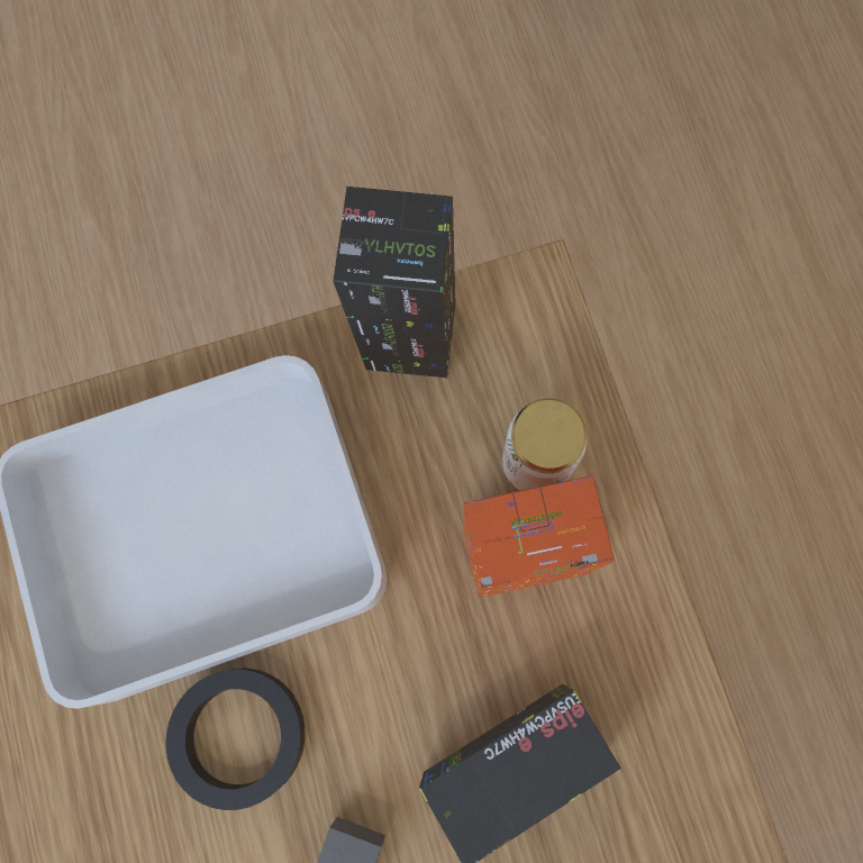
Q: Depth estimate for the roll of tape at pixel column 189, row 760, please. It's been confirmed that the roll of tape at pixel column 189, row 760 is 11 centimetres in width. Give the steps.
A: Actual size = 11.0 cm (your figure)
Edge pixels: (166, 739), (305, 739)
Apparent size = 305 − 166 = 139 px
Focal length ≈ 920 px
Depth = focal length × actual size ÷ apparent size = 920 × 11.0 ÷ 139 = 72.8 cm
